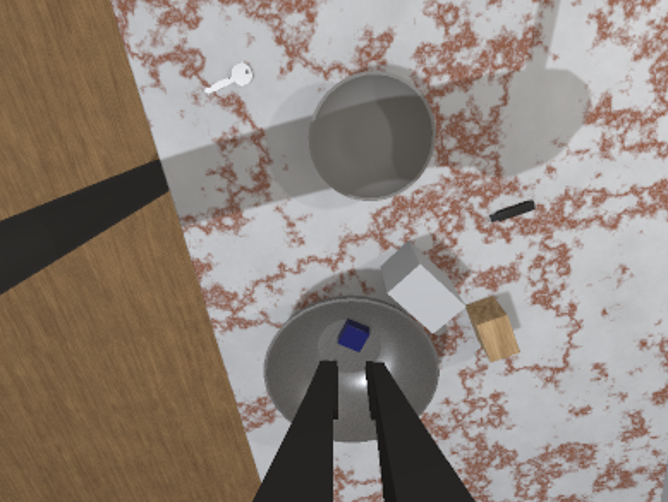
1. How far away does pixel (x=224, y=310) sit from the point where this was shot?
around 464 millimetres
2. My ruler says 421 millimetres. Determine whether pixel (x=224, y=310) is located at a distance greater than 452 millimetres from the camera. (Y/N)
N
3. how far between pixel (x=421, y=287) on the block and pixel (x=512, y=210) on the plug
around 115 millimetres
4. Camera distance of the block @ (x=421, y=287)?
around 347 millimetres
